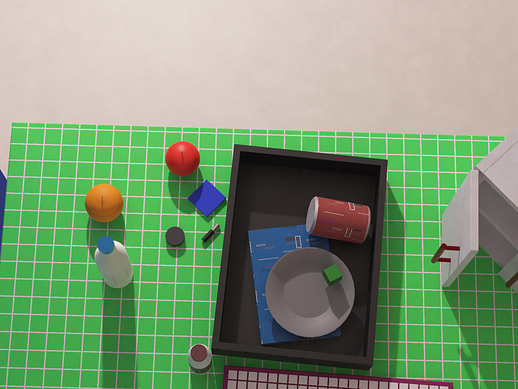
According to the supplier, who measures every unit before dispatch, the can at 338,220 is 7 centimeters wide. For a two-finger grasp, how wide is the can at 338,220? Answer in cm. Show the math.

Physical size ≈ 7.0 cm (your figure)
There's nothing to calculate: the width is 7.0 cm.
